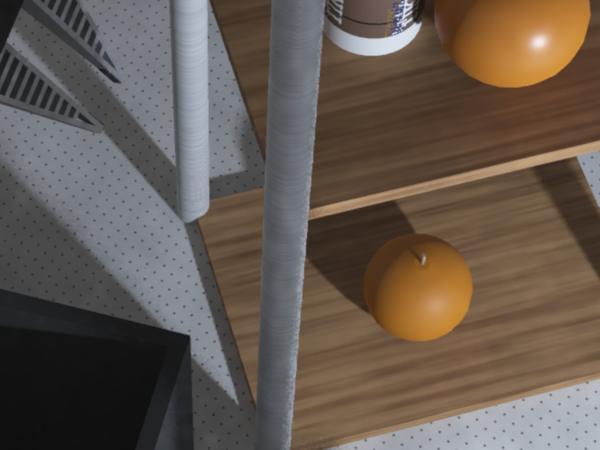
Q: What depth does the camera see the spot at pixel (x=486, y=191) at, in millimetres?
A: 1276mm.
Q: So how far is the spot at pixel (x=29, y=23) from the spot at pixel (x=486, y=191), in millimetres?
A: 354mm.
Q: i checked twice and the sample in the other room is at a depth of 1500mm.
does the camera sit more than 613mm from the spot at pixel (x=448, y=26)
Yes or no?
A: Yes.
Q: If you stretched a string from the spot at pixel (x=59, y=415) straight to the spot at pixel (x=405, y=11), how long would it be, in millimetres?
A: 330mm.
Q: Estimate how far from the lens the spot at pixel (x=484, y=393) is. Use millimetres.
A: 1200mm.
